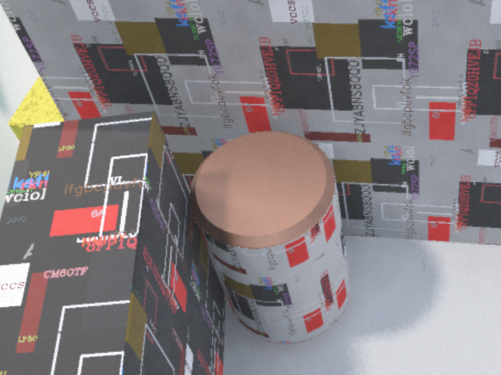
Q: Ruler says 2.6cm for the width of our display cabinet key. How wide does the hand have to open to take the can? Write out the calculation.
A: Distance from the camera ≈ 39.3 cm
Opposite edges: (206, 247), (341, 228)
Size in pixels = √((341 − 206)² + (247 − 228)²) = 136 px
Focal length ≈ 770 px
Real size = distance from the camera × size in pixels / focal length = 39.3 × 136 / 770 = 6.9 cm
